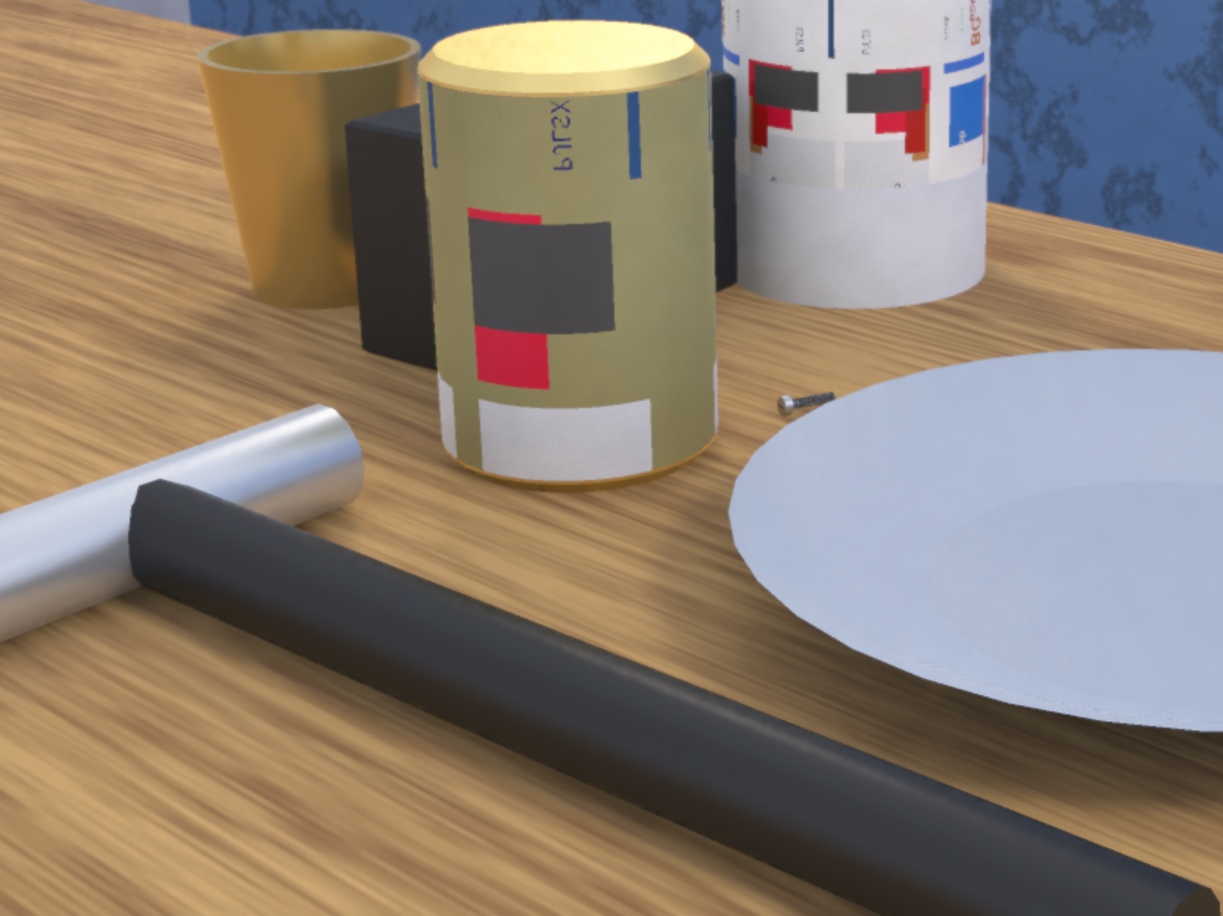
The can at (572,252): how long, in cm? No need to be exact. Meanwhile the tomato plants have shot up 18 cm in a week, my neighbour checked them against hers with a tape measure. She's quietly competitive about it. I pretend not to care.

12 cm

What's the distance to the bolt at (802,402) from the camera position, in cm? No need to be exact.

61 cm

